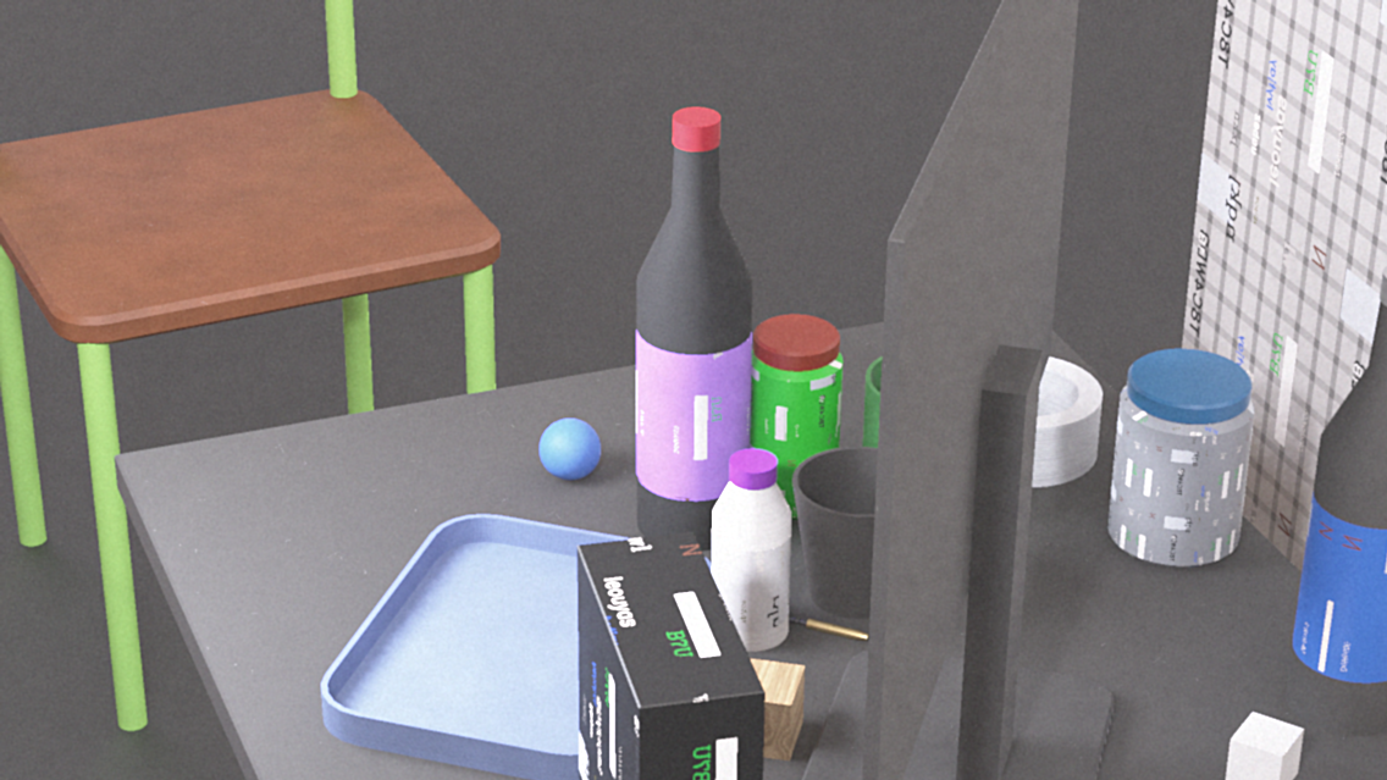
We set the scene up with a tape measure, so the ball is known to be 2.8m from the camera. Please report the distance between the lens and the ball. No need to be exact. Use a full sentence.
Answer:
The ball is at a depth of 2.8m.
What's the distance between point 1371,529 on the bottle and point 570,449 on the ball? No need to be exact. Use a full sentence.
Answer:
The direct distance between point 1371,529 on the bottle and point 570,449 on the ball works out to 0.8m.
